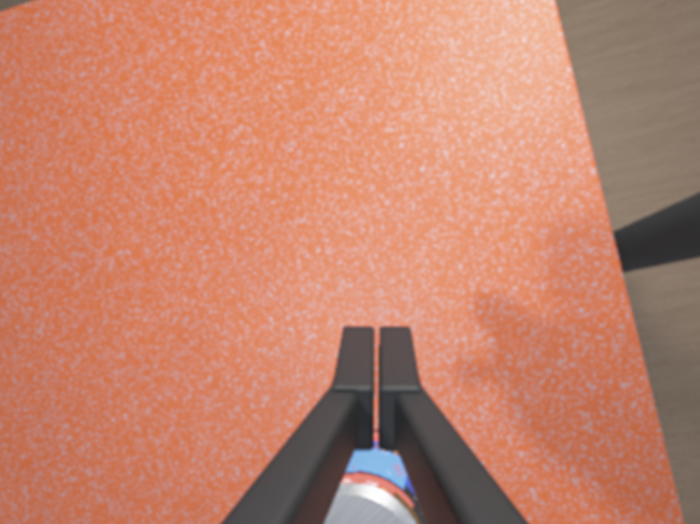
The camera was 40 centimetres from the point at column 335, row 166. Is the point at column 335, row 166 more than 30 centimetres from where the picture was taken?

Yes

